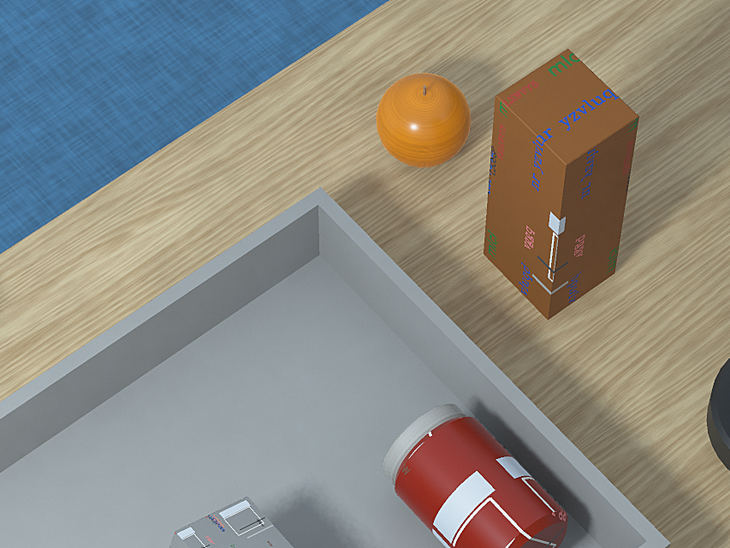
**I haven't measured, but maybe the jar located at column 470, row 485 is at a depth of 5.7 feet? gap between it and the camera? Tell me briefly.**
Roughly 6.1 feet from the viewpoint.

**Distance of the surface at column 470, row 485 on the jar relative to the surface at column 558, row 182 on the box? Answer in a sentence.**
I'd say 0.8 feet.

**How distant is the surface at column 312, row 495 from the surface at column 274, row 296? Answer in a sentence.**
It's about 0.6 feet.

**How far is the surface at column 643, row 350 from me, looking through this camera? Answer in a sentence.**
The depth is 6.6 feet.

